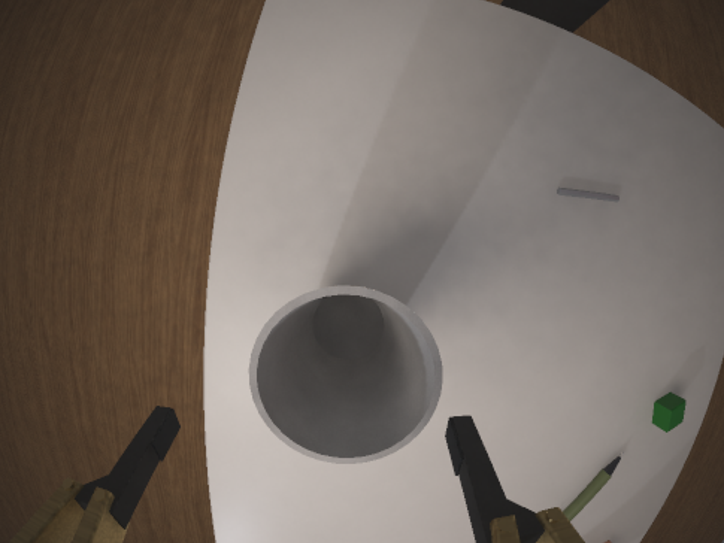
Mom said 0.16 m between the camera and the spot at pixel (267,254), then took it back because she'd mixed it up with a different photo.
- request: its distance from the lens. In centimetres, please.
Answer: 20.7 cm
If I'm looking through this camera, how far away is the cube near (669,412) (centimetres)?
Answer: 20.2 cm
